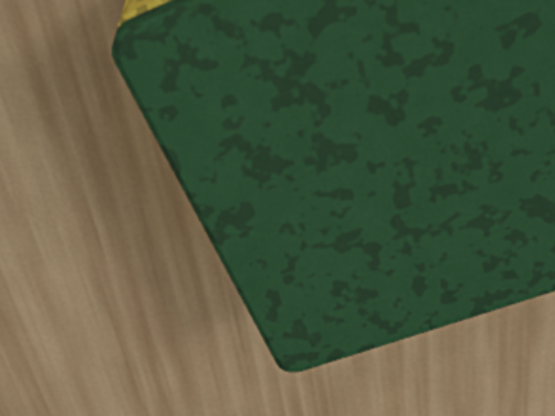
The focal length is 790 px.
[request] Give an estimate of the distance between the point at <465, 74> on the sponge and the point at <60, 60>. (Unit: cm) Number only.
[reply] 6.7
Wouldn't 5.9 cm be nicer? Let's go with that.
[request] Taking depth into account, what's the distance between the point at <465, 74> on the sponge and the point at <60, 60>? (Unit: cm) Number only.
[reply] 6.7
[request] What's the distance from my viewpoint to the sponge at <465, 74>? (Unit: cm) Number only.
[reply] 10.4
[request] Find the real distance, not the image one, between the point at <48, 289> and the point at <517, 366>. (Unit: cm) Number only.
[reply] 10.2
